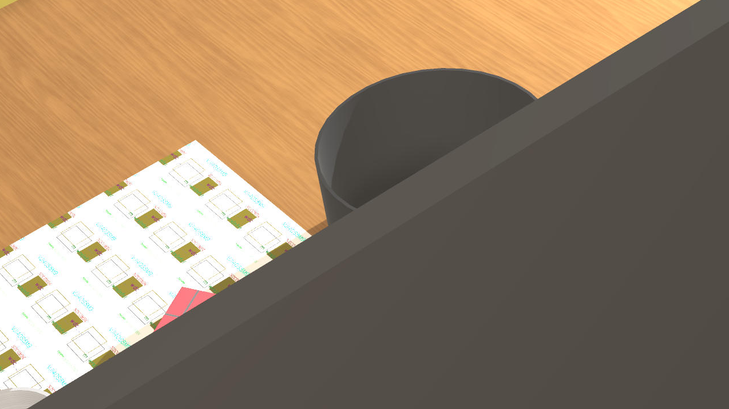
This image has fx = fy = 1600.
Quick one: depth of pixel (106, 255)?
143 cm.

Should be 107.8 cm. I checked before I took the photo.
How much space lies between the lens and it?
107.8 cm.

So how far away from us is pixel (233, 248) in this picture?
107 cm.

